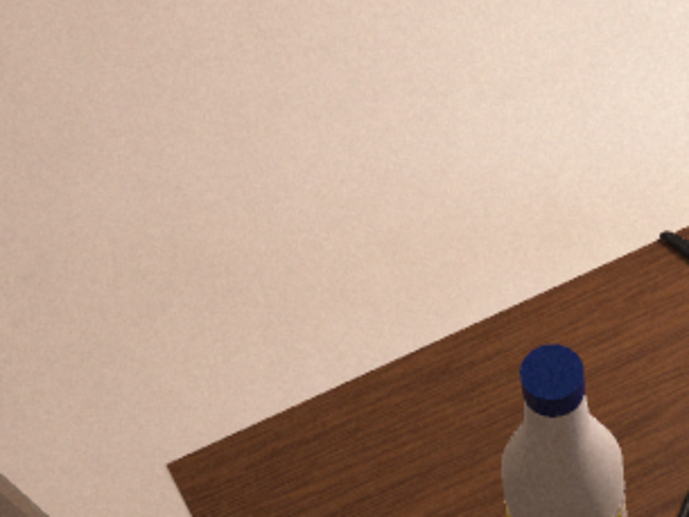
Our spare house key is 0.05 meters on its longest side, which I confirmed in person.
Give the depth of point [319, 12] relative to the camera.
roughly 1.98 meters

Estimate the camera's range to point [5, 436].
roughly 1.86 meters

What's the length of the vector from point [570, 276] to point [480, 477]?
roughly 0.13 meters

